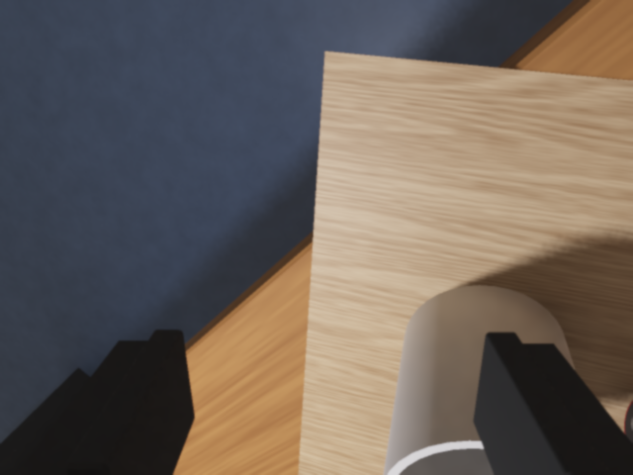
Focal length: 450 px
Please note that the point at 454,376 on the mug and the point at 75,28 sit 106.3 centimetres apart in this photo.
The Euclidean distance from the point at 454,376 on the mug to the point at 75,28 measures 106.3 centimetres.
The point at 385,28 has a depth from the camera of 77 centimetres.
